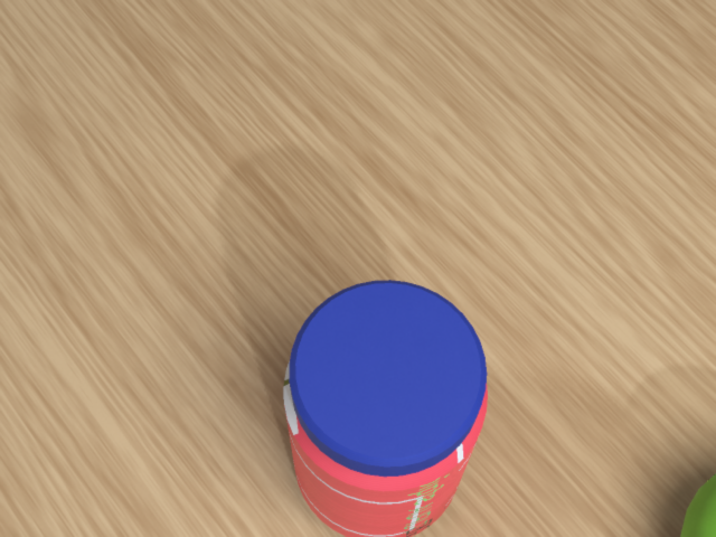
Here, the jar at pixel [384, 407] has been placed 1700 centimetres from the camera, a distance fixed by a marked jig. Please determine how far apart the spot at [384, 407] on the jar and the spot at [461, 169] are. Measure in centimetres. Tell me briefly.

Looks like 18.1 centimetres.

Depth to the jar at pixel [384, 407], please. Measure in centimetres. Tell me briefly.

About 29.2 centimetres, going by the photo. Is 1700 centimetres a typo?

